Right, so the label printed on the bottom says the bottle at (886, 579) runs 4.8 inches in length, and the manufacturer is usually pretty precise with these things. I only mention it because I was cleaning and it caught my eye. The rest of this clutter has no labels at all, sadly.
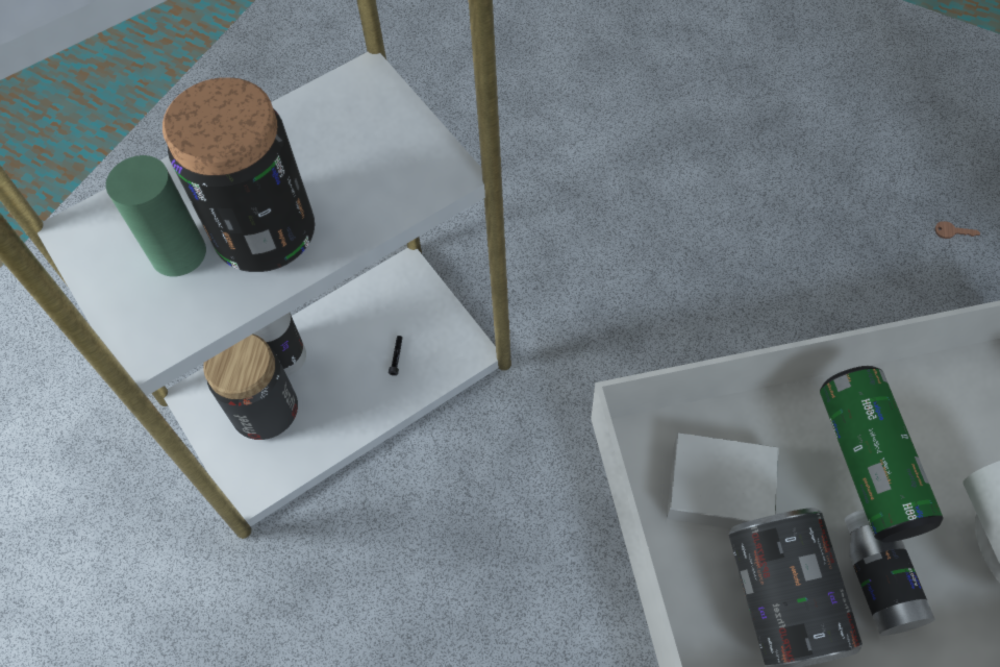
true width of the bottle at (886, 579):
2 inches.
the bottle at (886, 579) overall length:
4.8 inches.
